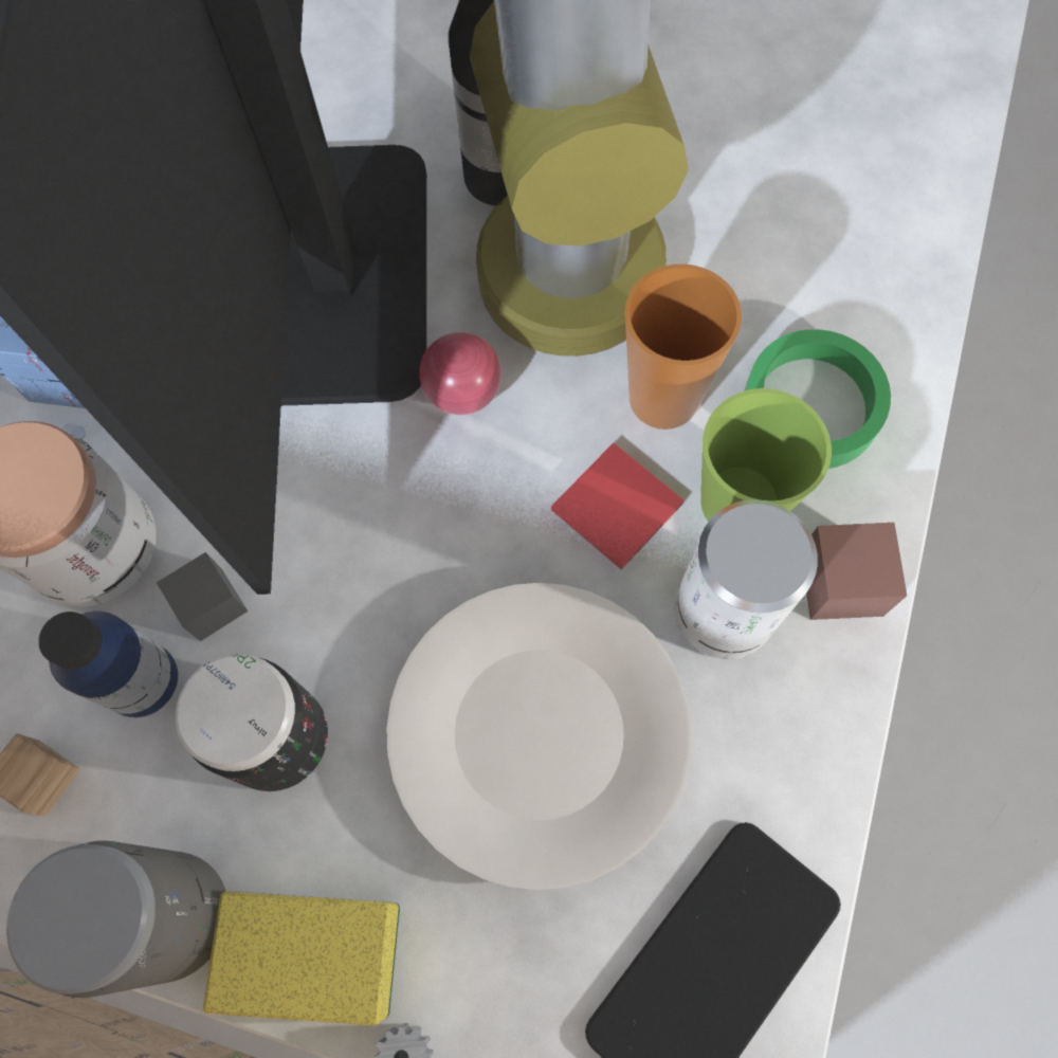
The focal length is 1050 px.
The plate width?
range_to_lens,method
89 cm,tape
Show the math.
Depth = 89.0 cm (as stated)
Edges: (431, 628), (646, 844)
Size in pixels = √((646 − 431)² + (844 − 628)²) = 305 px
True size = depth × size in pixels ÷ focal length = 89.0 × 305 ÷ 1050 = 25.9 cm
